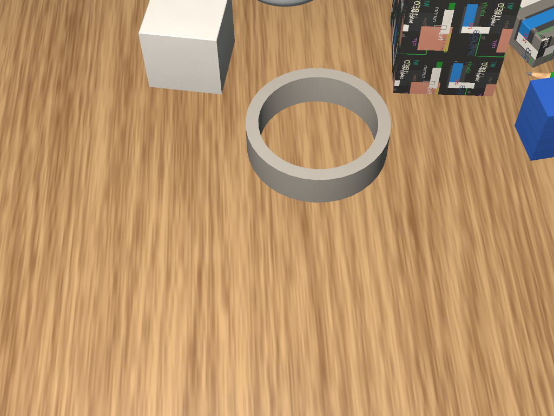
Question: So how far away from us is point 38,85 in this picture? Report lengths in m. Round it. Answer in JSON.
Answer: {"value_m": 0.57}

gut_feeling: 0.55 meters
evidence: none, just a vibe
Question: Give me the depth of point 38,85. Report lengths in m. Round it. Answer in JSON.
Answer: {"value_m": 0.57}

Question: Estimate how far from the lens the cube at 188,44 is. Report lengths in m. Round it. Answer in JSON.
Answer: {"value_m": 0.53}

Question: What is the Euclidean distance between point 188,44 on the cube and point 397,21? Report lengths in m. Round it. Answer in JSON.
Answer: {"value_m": 0.14}

